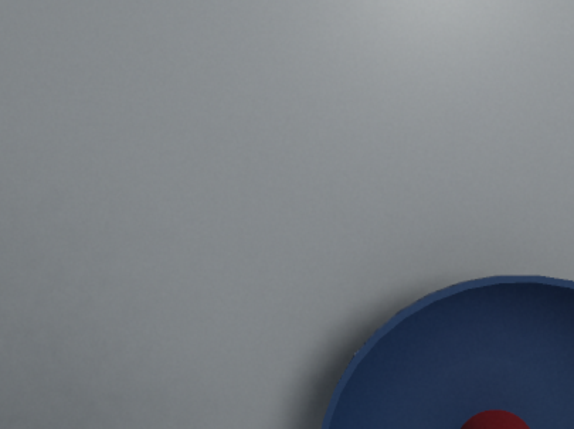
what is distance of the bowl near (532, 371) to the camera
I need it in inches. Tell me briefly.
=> About 12.4 inches from the camera.
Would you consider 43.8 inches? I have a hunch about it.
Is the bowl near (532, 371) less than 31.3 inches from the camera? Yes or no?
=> yes
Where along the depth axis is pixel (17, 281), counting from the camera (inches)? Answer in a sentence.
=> It's about 12.2 inches away.
